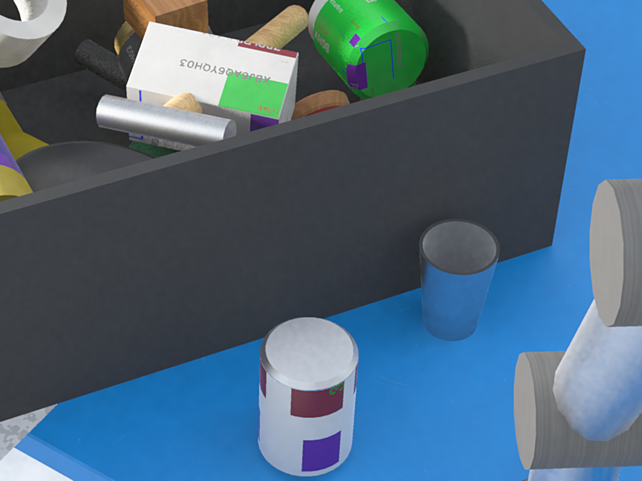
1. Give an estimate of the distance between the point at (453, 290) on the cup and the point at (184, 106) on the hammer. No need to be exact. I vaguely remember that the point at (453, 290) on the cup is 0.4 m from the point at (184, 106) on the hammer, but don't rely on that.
0.3 m
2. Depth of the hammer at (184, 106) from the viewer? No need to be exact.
1.5 m
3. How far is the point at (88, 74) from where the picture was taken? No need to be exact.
1.8 m
